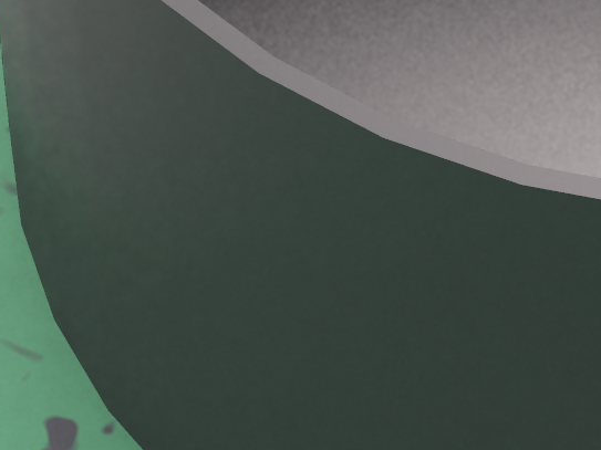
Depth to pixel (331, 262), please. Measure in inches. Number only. 28.1
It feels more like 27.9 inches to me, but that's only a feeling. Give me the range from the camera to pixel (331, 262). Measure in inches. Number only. 28.1
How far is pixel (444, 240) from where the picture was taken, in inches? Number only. 27.5
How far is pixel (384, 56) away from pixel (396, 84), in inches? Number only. 0.2
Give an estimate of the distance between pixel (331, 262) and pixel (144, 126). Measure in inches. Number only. 1.2
